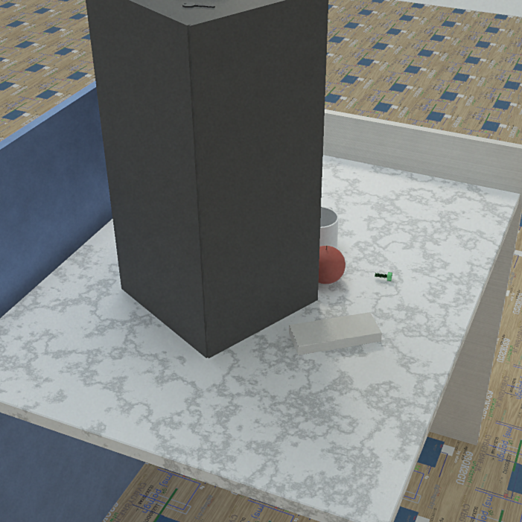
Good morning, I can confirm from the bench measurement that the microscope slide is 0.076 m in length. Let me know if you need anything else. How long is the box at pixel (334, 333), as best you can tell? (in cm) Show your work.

Distance ≈ 158.6 cm
Edges: (292, 340), (377, 326)
Size in the image = √((377 − 292)² + (340 − 326)²) = 86 px
Focal length ≈ 860 px
True size = distance × size in the image ÷ focal length = 158.6 × 86 ÷ 860 = 15.9 cm
